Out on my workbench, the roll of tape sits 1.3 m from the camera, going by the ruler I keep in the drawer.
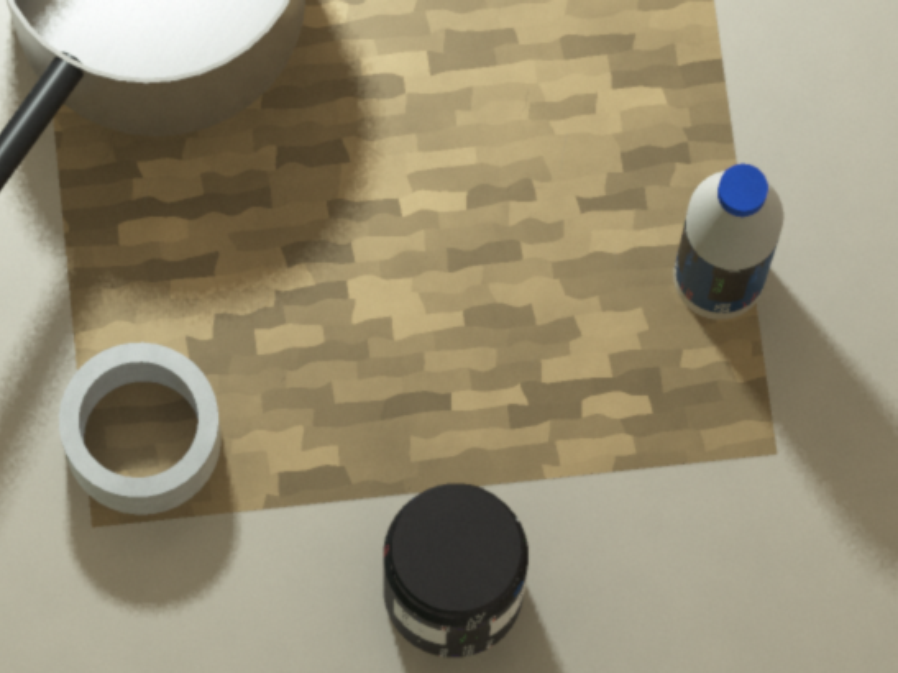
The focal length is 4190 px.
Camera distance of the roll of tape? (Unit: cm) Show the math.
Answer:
Depth ~ 130.0 cm, as given
Answer: 130.0 cm
